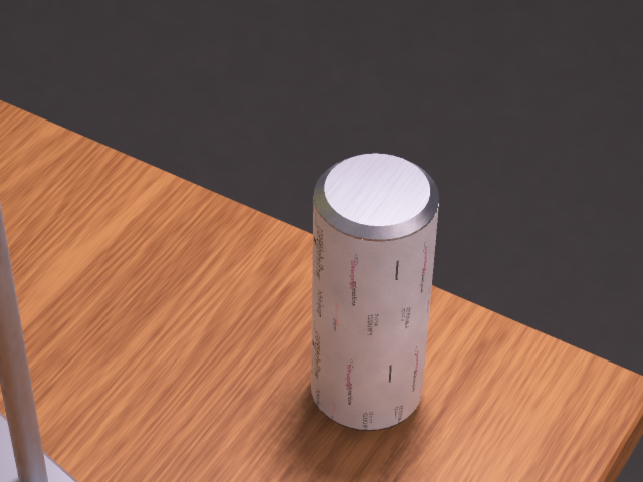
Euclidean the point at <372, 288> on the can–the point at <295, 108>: 133.2 centimeters
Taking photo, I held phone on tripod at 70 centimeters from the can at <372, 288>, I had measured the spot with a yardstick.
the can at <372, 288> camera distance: 70 centimeters
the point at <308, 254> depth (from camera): 85.6 centimeters
